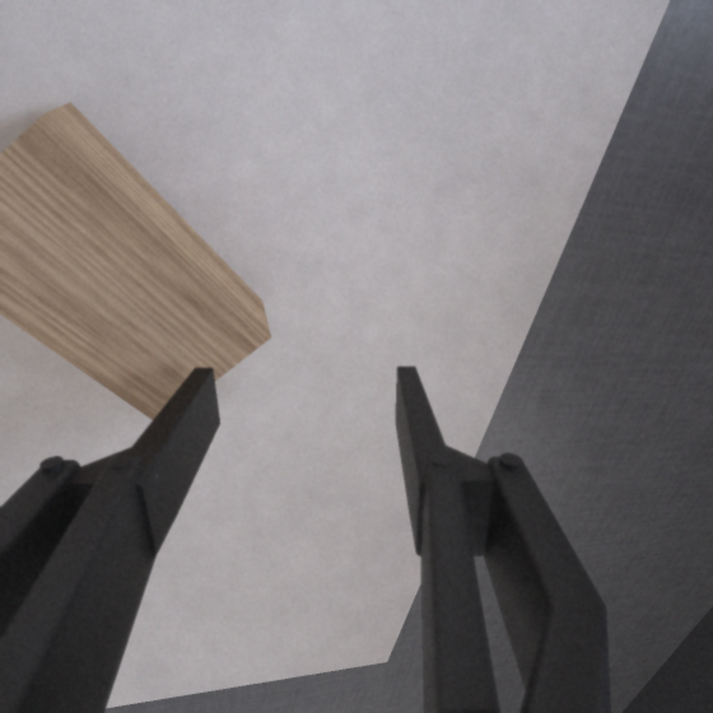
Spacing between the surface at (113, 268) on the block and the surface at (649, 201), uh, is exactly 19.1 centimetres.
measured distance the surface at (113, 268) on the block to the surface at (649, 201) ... 19.1 centimetres
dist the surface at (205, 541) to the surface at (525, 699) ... 19.5 centimetres
